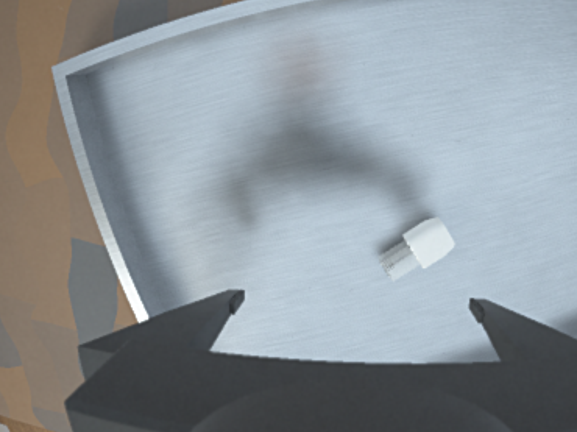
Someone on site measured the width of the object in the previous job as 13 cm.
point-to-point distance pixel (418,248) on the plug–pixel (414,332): 5.7 cm.
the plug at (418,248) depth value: 18.2 cm.
